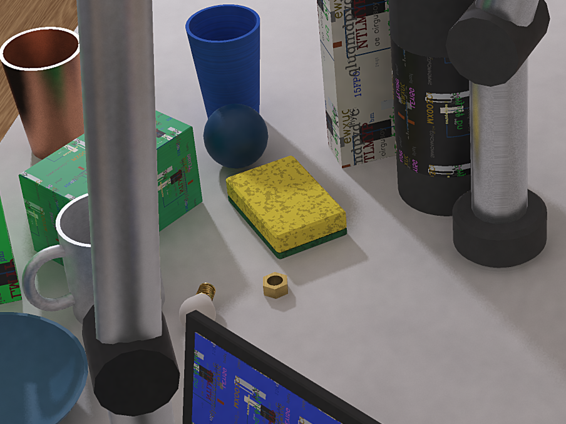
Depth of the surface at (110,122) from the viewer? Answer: 97.3 centimeters
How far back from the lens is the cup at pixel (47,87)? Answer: 147.3 centimeters
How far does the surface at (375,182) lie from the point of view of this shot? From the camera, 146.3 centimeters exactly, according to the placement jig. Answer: 146.3 centimeters
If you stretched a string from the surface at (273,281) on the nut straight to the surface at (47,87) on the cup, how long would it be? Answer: 28 centimeters
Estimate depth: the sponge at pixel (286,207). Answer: 140.4 centimeters
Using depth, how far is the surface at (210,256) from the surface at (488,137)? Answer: 25.7 centimeters
